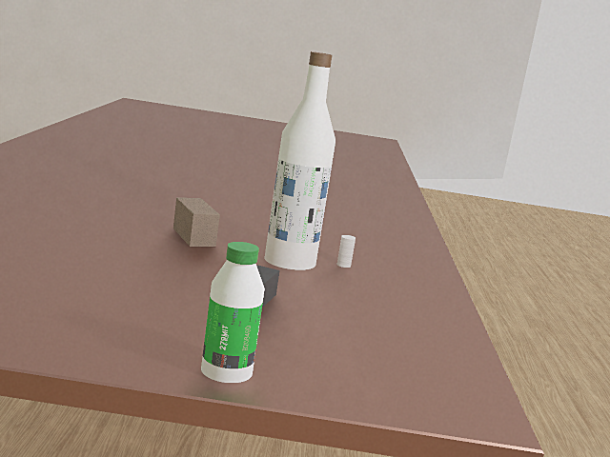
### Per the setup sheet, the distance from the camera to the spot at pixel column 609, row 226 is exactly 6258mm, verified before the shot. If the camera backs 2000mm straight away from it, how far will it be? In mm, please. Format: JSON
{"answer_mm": 8258}

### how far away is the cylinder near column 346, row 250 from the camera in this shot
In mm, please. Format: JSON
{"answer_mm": 1372}

